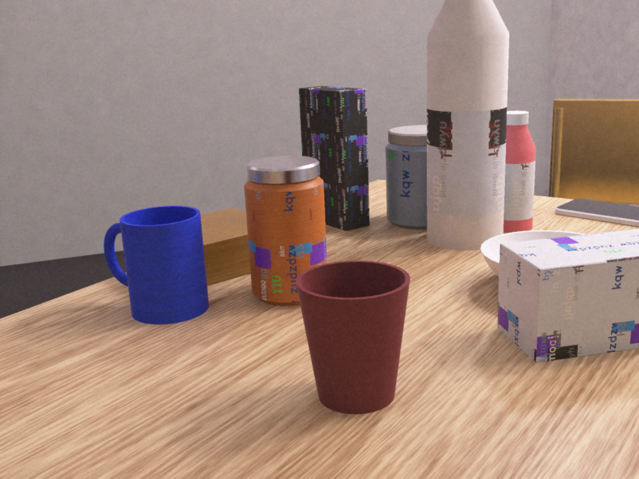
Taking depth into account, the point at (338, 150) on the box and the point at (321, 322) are 454 millimetres apart.
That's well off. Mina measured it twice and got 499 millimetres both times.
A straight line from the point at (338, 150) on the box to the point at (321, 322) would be 499 millimetres long.
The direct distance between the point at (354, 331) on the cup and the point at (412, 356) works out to 134 millimetres.
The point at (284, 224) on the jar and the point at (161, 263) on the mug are 124 millimetres apart.
